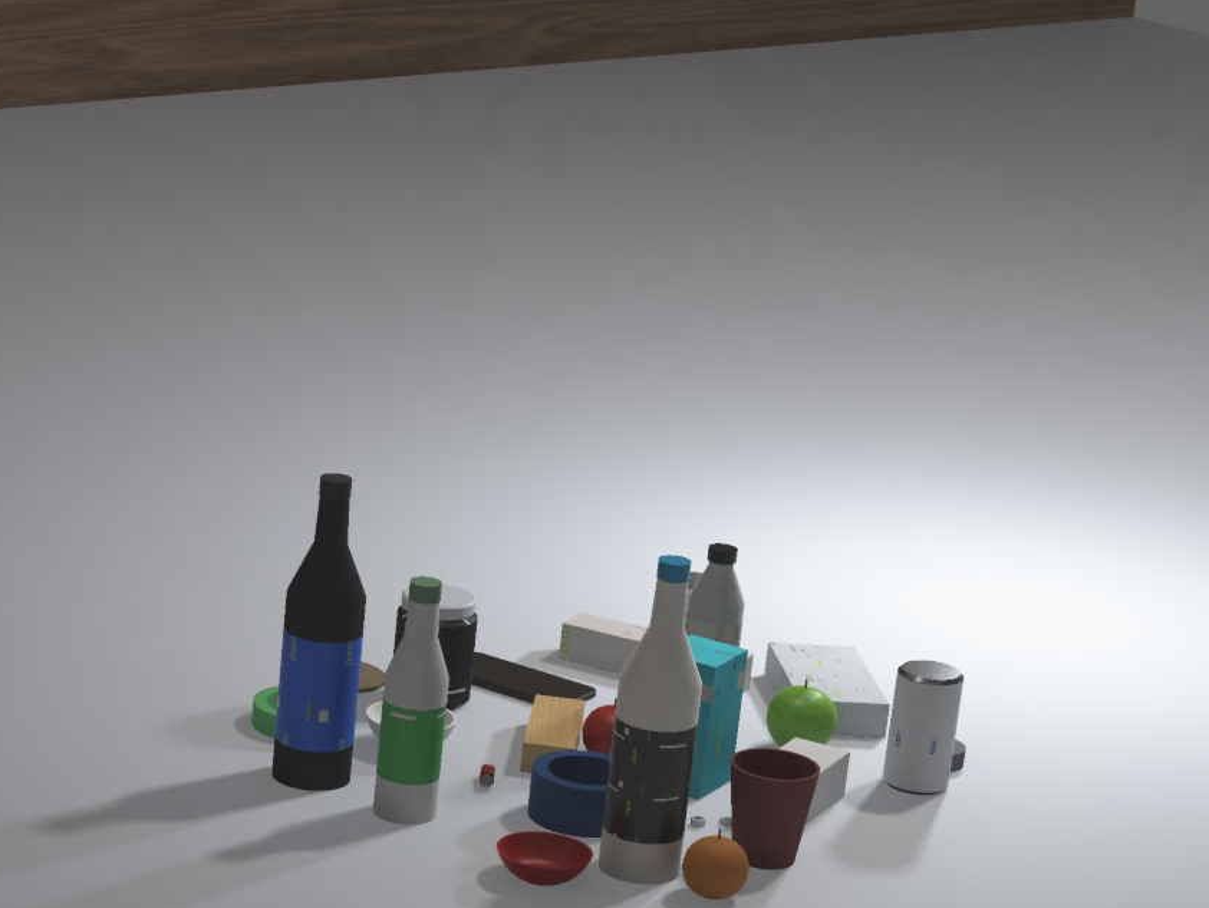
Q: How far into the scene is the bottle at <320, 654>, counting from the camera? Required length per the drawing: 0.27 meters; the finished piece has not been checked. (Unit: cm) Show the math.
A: True span: about 30.8 cm
Opposite edges: (310, 789), (336, 472)
Apparent span = sqrt((336 - 310)^2 + (789 - 472)^2) = 318 px
Focal length: about 3760 px
Depth = focal length * true span / apparent span = 3760 * 30.8 / 318 = 364.2 cm
